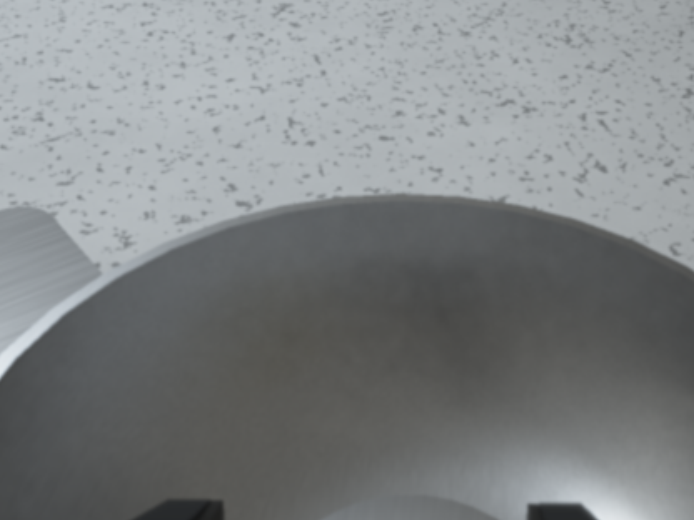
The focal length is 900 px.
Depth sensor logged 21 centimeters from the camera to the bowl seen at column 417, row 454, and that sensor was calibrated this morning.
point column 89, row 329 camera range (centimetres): 18
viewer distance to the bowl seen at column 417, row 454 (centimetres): 21
